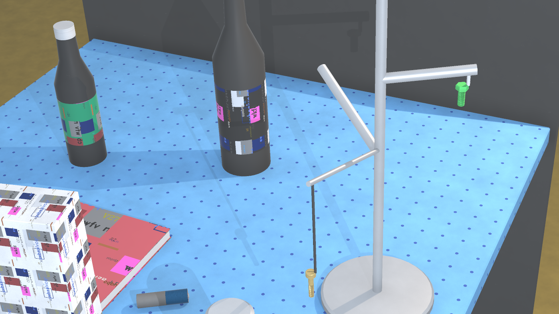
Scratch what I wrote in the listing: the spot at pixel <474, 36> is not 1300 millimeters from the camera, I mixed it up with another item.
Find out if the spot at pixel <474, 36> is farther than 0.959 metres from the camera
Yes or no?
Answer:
yes
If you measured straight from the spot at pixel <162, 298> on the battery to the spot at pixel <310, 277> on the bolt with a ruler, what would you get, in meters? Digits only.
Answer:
0.267
